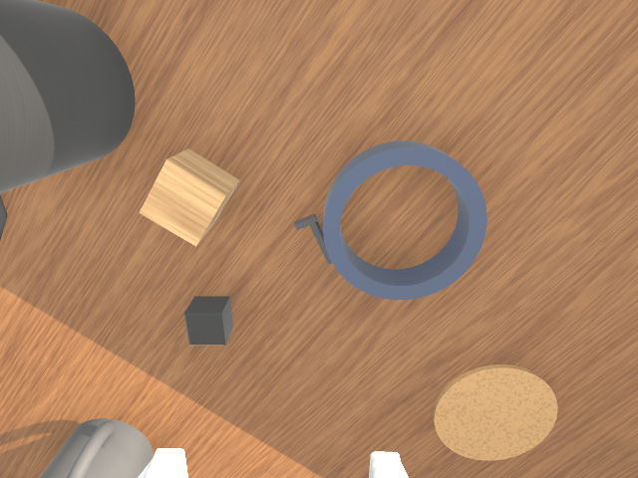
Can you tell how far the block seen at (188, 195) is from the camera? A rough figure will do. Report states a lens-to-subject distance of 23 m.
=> That 23 m doesn't fit this picture. I'd estimate 23 cm.
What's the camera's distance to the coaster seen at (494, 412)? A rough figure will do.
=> 32 cm.
